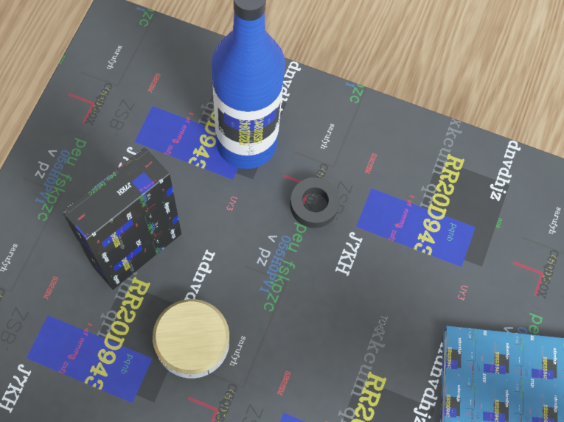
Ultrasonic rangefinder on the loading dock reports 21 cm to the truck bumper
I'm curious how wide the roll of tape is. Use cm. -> 5.7 cm
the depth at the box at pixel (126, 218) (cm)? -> 83.4 cm
